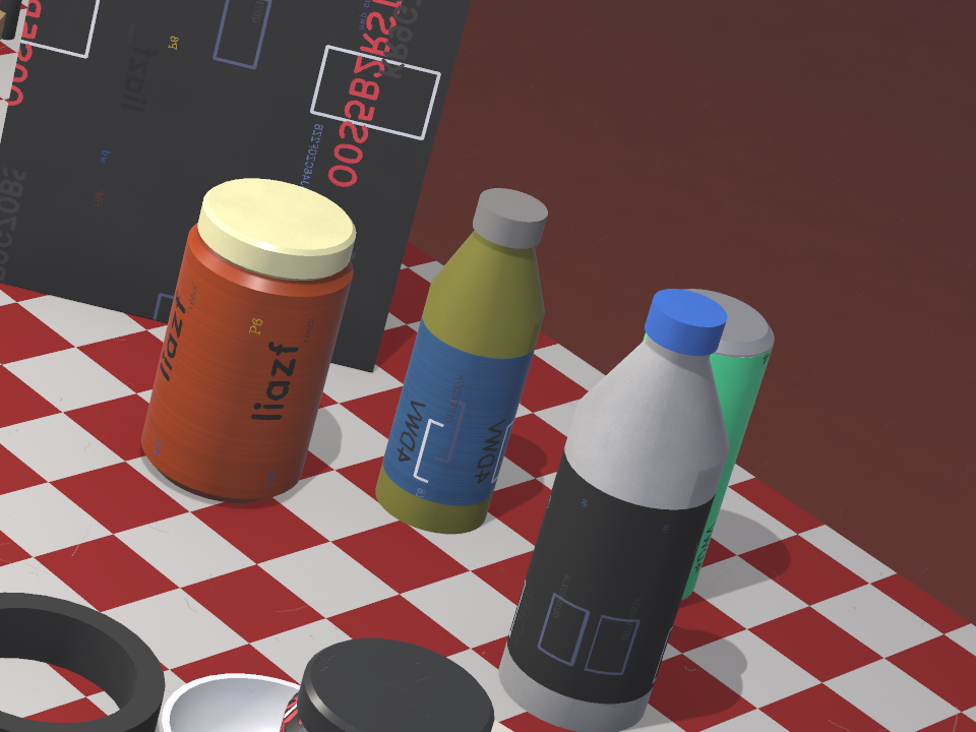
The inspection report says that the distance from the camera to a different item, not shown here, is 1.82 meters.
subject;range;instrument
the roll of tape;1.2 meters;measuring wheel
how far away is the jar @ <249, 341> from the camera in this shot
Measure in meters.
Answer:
1.29
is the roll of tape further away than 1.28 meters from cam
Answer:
no
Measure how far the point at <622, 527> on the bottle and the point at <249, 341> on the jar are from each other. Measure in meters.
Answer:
0.17
